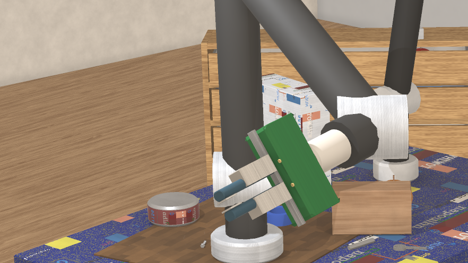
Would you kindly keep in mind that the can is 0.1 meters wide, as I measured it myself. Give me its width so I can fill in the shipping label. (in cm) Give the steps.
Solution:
Physical size = 10.0 cm (given)
Answer: 10.0 cm
